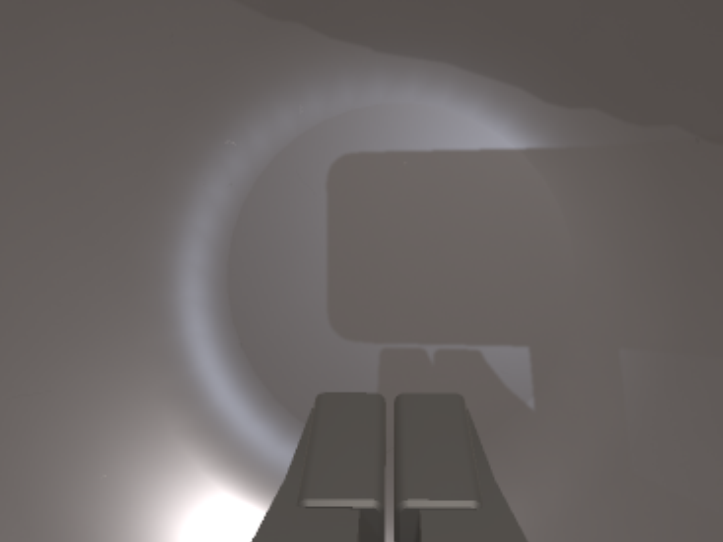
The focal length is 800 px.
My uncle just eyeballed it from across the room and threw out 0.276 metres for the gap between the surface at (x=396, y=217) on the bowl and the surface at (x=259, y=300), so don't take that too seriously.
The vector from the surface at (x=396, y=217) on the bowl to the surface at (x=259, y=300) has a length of 0.031 metres.
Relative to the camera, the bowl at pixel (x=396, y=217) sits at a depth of 0.146 metres.
